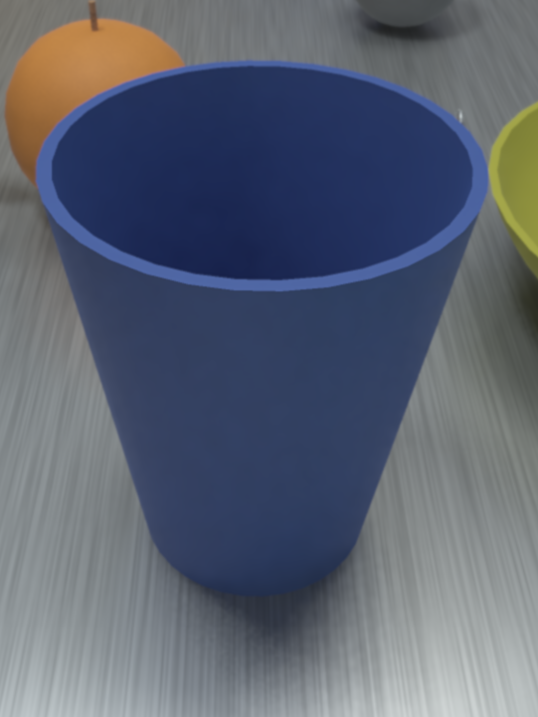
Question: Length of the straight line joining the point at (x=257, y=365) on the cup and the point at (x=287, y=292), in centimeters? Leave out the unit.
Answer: 1.9

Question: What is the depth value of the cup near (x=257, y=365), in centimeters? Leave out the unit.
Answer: 16.2

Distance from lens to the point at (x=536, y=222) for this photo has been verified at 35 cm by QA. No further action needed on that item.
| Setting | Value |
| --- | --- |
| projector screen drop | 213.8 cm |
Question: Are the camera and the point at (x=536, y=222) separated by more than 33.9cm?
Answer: yes

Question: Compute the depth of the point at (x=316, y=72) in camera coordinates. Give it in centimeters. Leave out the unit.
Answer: 22.2

